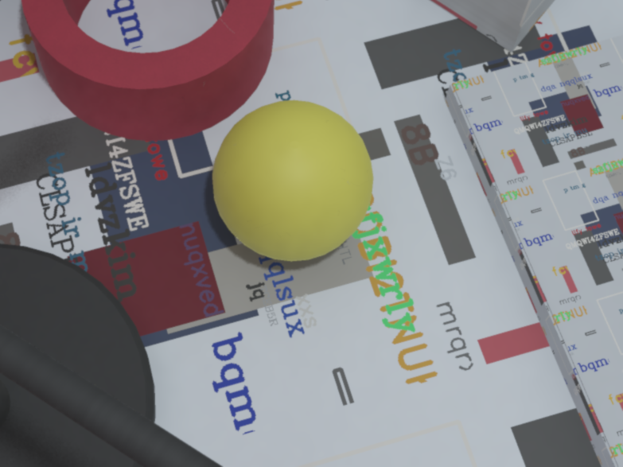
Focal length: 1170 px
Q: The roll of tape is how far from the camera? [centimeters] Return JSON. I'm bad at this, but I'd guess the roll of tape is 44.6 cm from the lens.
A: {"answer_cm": 49.1}
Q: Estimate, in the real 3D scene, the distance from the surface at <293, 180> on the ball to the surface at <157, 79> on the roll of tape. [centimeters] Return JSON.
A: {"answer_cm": 7.9}
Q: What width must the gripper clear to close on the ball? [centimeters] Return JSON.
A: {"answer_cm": 6.5}
